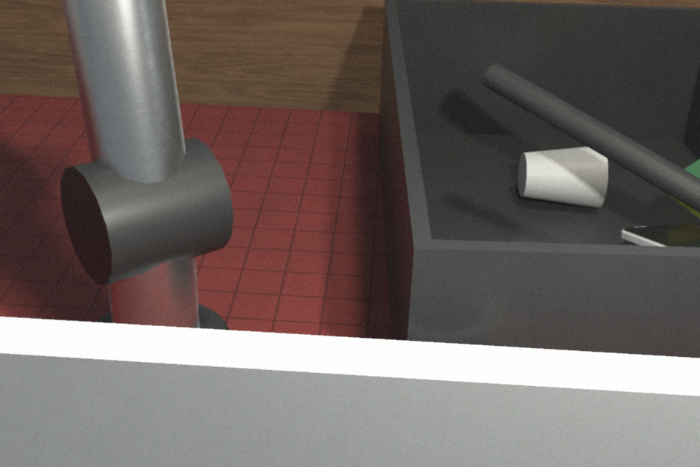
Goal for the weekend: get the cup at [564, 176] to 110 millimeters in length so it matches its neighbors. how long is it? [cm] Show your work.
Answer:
Depth ≈ 99.7 cm
Endpoints: (519, 166), (607, 179)
Size in the image = √((607 - 519)² + (179 - 166)²) = 89 px
Focal length ≈ 940 px
True size = depth × size in the image / focal length = 99.7 × 89 / 940 = 9.4 cm
